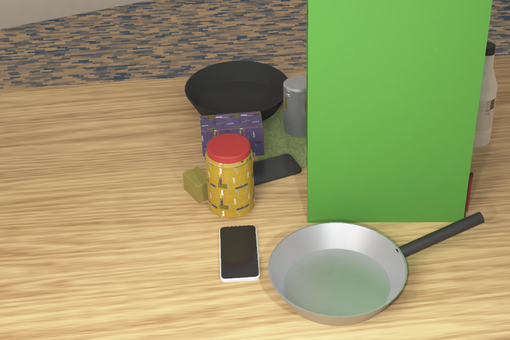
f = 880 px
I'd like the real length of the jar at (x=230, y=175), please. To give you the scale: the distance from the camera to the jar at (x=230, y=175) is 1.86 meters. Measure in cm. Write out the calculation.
Depth ≈ 186.0 cm (as stated)
Opposite edges: (228, 133), (231, 218)
Size in the image = √((231 - 228)² + (218 - 133)²) = 85 px
True size = depth · size in the image / focal length = 186.0 · 85 / 880 = 18.0 cm
